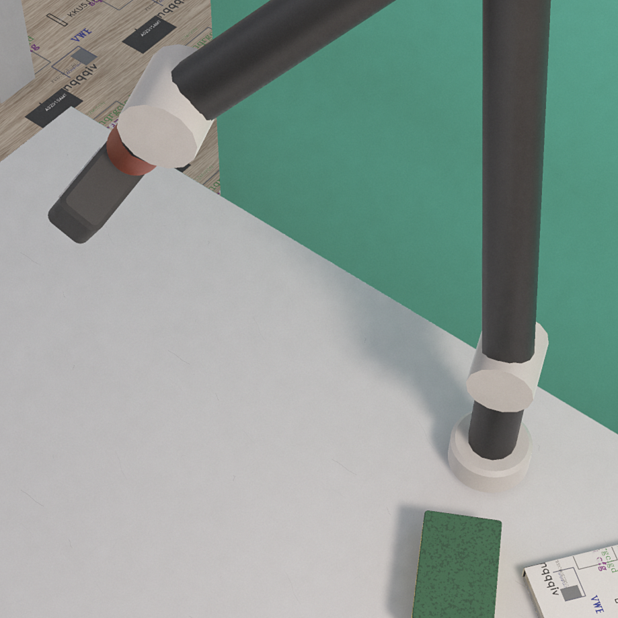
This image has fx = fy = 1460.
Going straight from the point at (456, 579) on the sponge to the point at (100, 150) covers 47.5 cm.
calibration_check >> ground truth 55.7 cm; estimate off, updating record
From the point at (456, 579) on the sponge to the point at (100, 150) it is 55.7 cm.
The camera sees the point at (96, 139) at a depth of 190.6 cm.
